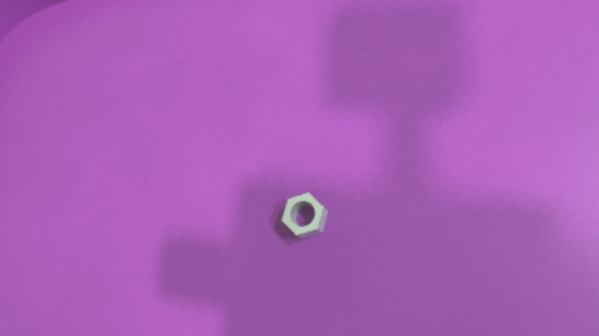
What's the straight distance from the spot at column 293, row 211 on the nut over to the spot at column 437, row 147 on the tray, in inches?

roughly 2.1 in

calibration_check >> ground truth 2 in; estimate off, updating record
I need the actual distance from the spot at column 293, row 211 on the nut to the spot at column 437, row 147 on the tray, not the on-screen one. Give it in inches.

2 in

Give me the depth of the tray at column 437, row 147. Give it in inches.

roughly 6.3 in

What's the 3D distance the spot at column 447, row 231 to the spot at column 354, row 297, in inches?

roughly 1.4 in

